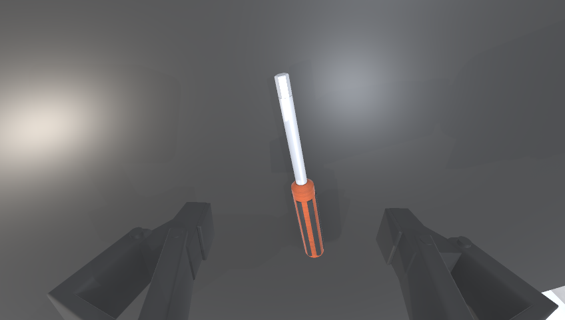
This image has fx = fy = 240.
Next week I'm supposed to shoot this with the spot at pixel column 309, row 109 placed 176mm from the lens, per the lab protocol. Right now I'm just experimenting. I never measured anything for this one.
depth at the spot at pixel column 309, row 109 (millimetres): 126
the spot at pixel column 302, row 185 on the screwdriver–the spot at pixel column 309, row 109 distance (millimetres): 44
